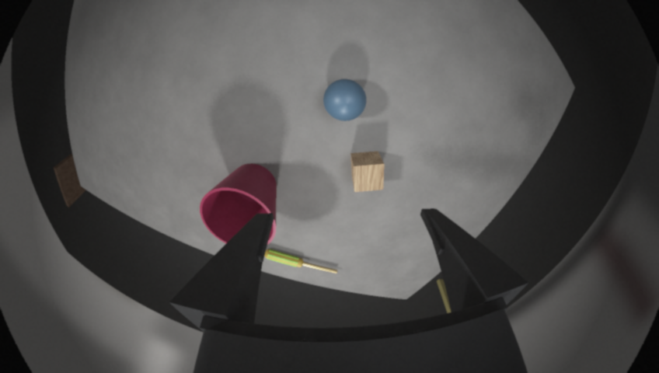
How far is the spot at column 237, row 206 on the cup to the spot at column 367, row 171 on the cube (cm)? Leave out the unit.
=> 17.7
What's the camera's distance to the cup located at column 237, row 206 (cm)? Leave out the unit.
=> 27.7
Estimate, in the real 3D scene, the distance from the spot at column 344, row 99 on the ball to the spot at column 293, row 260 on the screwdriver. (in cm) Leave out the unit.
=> 27.5
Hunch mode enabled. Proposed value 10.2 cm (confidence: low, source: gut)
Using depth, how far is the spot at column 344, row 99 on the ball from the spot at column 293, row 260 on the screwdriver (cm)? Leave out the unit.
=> 27.5
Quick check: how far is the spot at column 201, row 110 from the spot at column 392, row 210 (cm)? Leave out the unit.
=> 29.4
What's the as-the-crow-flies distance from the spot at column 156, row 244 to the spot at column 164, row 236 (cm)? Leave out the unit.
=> 22.8
